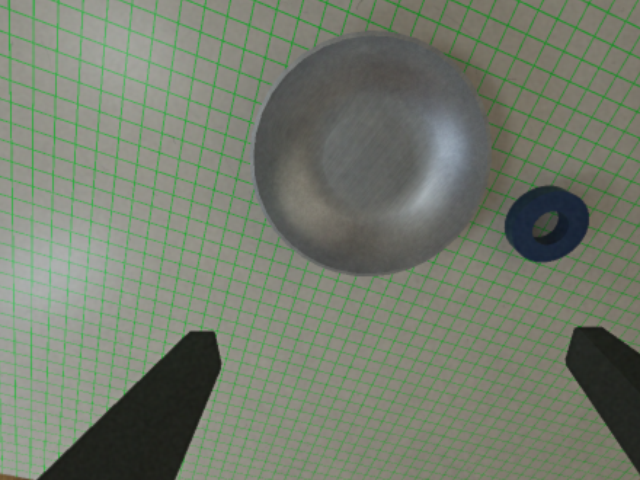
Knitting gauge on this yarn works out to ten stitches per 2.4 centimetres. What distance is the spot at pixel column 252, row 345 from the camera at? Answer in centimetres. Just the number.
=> 43
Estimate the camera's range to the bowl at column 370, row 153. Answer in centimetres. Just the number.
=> 34
